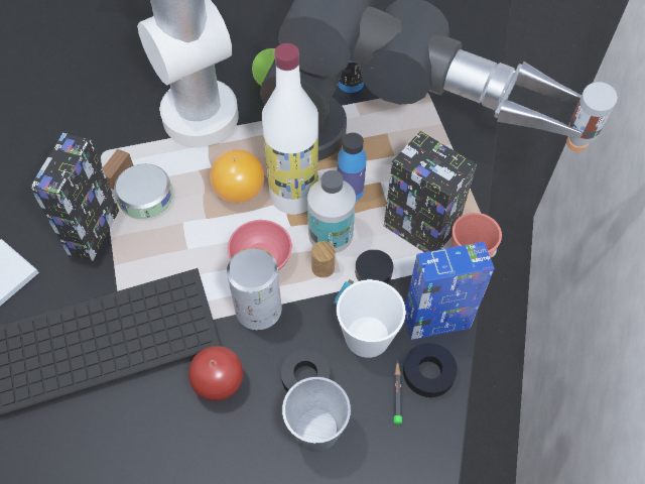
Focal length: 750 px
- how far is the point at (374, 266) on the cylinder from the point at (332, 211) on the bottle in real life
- 0.111 metres
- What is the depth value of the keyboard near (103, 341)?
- 1.025 metres
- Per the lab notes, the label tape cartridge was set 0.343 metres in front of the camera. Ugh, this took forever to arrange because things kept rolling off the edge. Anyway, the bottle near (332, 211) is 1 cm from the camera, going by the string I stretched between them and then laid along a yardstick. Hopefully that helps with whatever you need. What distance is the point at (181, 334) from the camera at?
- 1.034 metres
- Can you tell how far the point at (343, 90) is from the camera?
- 1.288 metres
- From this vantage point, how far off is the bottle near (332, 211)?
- 1 cm can't be right. It looks like about 1.032 metres.
